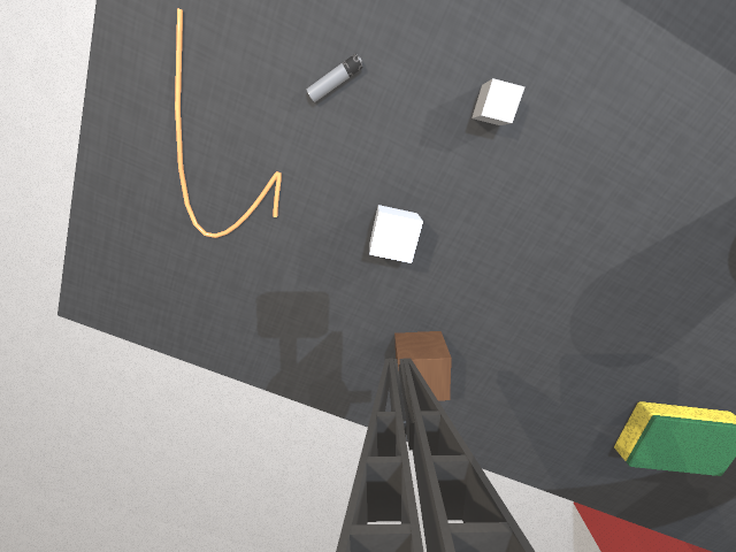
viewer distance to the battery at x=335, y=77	23.7 cm
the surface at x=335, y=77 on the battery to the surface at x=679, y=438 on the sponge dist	47.9 cm
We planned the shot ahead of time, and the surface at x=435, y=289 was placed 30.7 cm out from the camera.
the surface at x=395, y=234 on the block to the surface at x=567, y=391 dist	26.7 cm
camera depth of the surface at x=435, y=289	30.7 cm
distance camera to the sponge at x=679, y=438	33.6 cm
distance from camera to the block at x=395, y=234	25.3 cm
